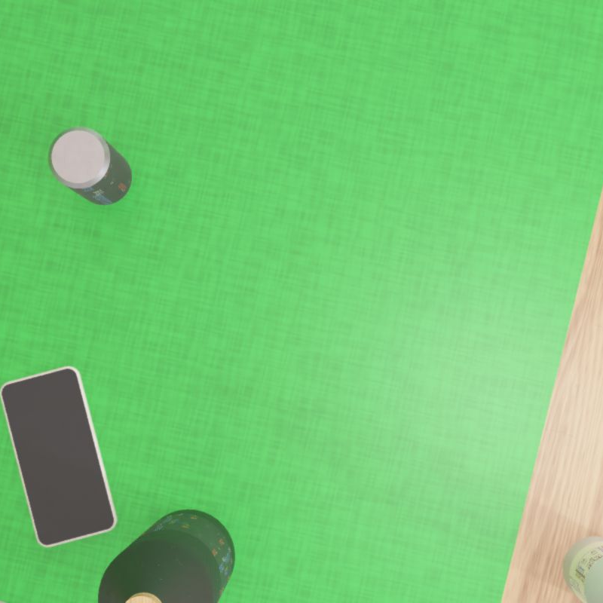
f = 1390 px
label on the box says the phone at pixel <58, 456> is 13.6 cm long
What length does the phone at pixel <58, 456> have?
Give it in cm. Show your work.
Physical span ≈ 13.6 cm (given)
No estimate is needed, so the answer is 13.6 cm.
